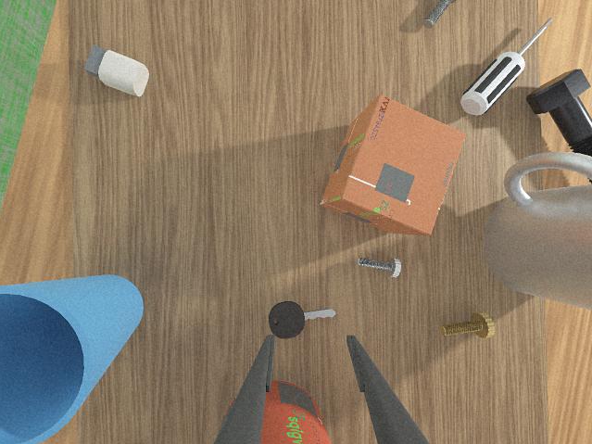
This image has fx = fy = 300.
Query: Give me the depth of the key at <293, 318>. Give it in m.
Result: 0.221 metres.
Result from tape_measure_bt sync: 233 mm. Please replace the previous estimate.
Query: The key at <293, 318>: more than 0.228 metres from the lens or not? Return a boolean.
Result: True
